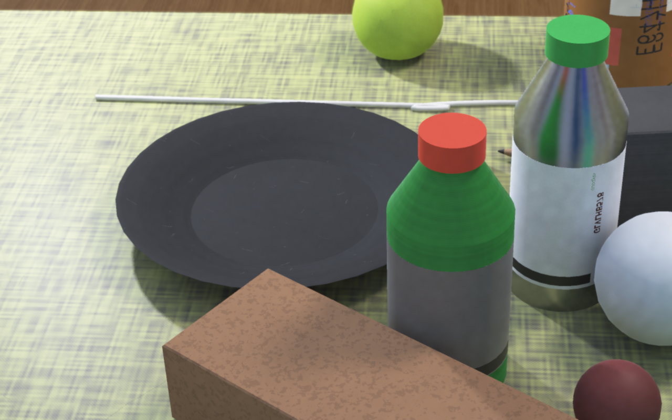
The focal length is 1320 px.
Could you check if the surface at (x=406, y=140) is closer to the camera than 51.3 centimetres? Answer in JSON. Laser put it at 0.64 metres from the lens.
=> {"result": false}
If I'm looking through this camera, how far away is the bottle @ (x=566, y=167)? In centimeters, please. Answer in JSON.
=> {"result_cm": 51.2}
